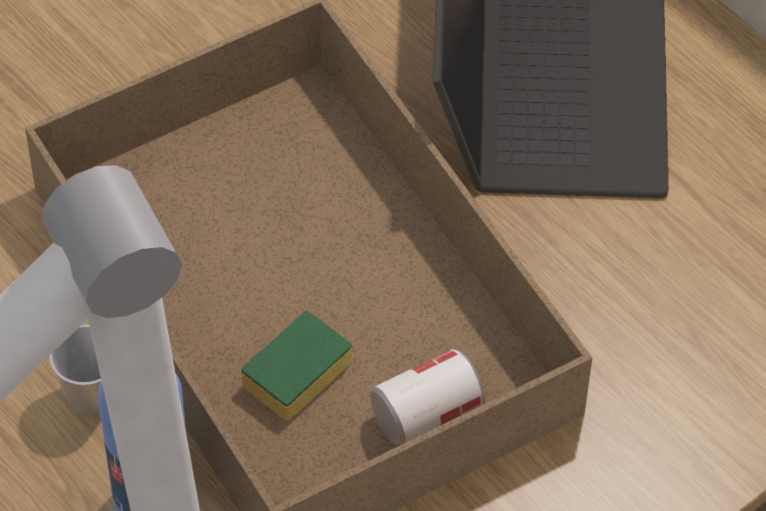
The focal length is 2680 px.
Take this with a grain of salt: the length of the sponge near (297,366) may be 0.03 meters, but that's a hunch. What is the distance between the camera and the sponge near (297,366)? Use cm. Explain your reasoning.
Physical span ~ 11.8 cm
Endpoints: (259, 400), (333, 330)
Span in the image = sqrt((333 - 259)**2 + (400 - 330)**2) = 102 px
Depth = focal length * physical span / span in the image = 2680 * 11.8 / 102 = 310.0 cm
